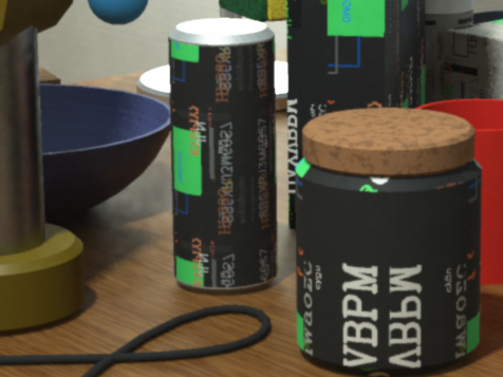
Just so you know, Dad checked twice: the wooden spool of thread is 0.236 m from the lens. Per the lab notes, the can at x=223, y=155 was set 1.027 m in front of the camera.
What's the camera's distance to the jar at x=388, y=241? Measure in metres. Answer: Depth: 0.913 m.
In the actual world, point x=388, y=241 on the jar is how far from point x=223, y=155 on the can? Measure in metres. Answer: Straight line: 0.149 m.
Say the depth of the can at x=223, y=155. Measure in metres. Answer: That's given as 1.027 m.
